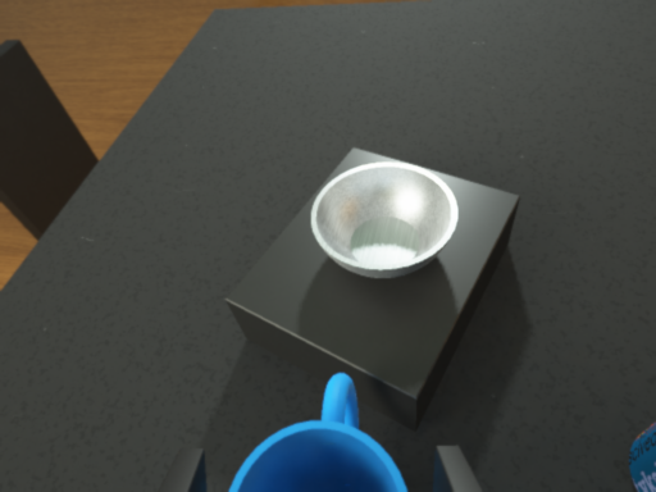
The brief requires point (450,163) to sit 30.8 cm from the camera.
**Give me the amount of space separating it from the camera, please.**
42 cm.

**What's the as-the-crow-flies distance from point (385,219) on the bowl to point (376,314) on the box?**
7.1 cm.

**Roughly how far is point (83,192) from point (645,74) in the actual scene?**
56.7 cm.

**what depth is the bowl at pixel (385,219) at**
31.2 cm.

